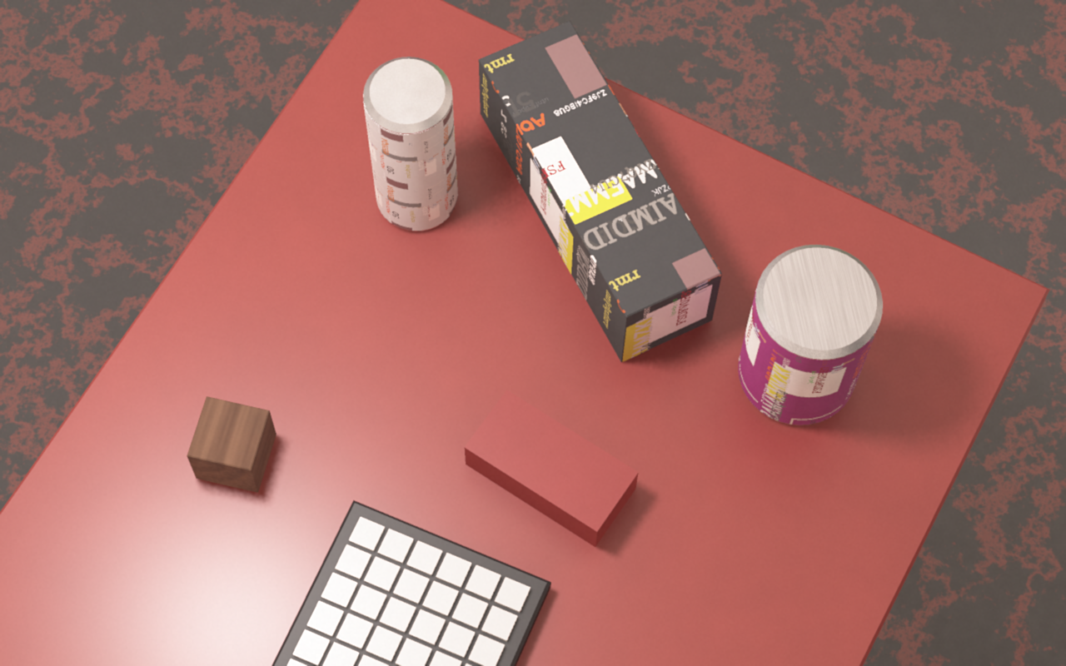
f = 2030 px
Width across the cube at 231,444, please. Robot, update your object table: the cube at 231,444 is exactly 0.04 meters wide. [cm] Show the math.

True size = 4.0 cm (given)
There's nothing to calculate: the width is 4.0 cm.
